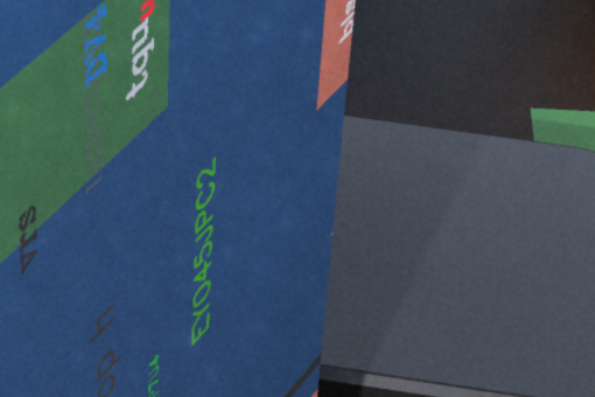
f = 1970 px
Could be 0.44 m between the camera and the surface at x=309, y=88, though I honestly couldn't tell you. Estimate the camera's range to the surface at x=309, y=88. 0.261 m.
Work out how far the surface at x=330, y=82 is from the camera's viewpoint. 0.267 m.
